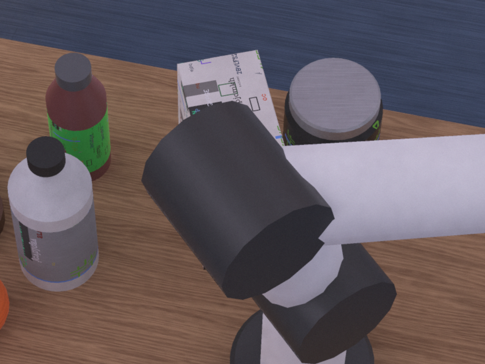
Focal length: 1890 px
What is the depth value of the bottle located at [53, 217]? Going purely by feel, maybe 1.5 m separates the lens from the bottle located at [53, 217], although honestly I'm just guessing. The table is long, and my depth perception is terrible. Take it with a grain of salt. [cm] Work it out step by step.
True span ≈ 6.6 cm
Endpoints: (12, 218), (94, 209)
Span in pixels = √((94 - 12)² + (218 - 209)²) = 82 px
Depth = focal length · true span / span in pixels = 1890 · 6.6 / 82 = 152.1 cm
